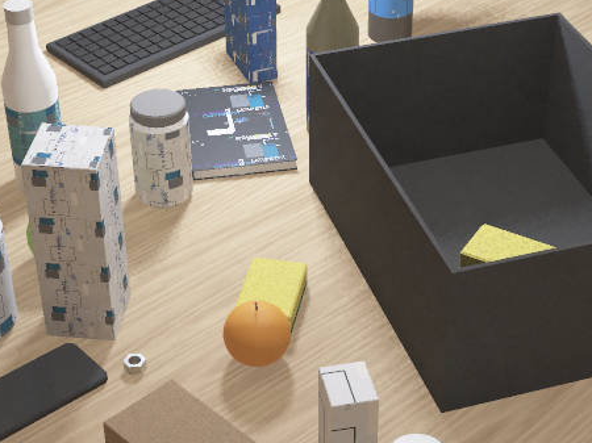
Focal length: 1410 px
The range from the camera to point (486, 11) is 6.4 ft.
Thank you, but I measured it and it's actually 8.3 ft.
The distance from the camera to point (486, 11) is 8.3 ft.
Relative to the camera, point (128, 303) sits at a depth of 6.2 ft.
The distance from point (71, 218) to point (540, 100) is 2.6 ft.
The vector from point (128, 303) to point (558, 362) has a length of 1.9 ft.
